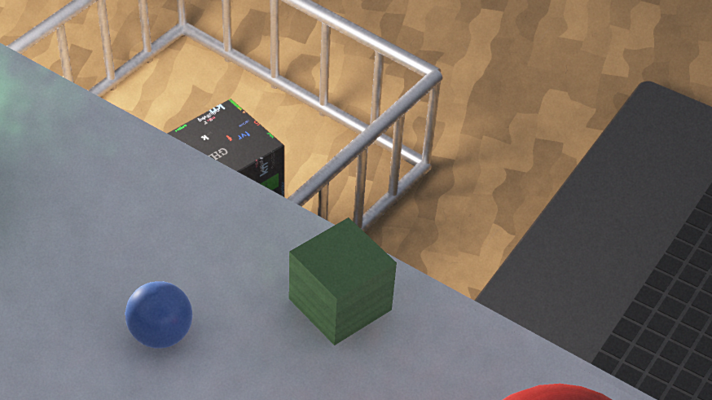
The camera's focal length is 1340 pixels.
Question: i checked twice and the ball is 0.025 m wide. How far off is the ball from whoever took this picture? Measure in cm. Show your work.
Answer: Actual size = 2.5 cm (your figure)
Opposite edges: (125, 314), (191, 314)
Apparent size = 191 - 125 = 66 px
Distance from the camera = focal length · actual size / apparent size = 1340 · 2.5 / 66 = 50.8 cm
